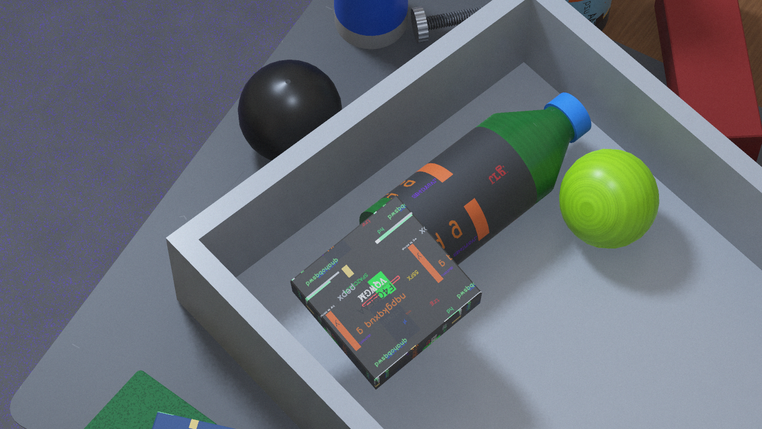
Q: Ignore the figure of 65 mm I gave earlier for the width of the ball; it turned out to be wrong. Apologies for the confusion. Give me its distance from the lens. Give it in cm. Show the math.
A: True size ≈ 6.3 cm
Opposite edges: (242, 131), (323, 73)
Size in the image = √((323 − 242)² + (131 − 73)²) = 100 px
Focal length ≈ 1970 px
Distance = focal length × true size / size in the image = 1970 × 6.3 / 100 = 124.1 cm
